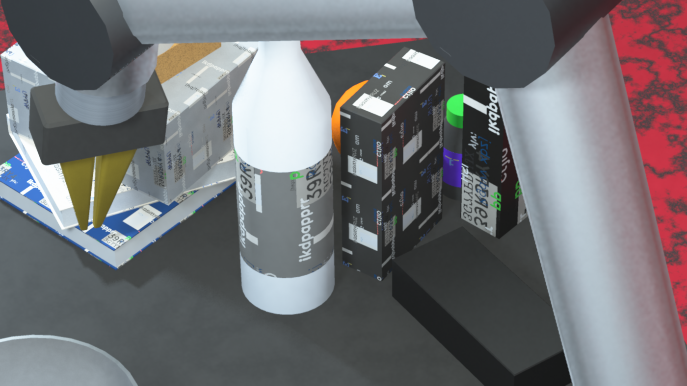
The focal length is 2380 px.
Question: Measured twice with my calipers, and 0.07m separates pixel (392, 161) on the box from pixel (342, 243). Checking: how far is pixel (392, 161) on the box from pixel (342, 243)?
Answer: 0.07m

